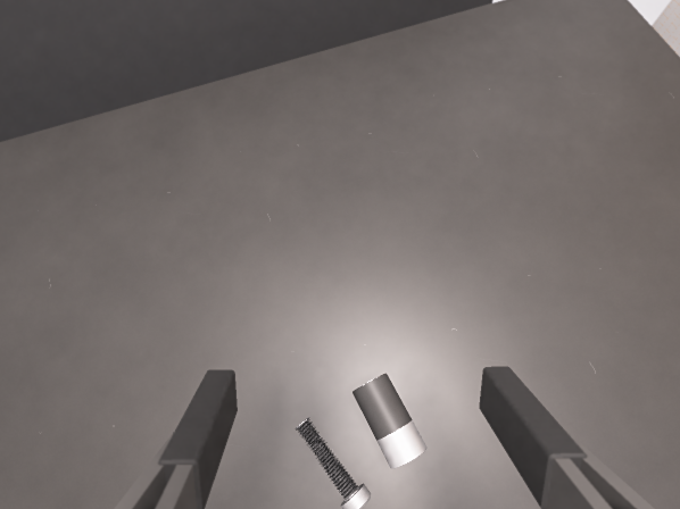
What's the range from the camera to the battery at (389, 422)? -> 238 mm
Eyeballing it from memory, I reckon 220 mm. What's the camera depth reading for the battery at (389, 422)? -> 238 mm
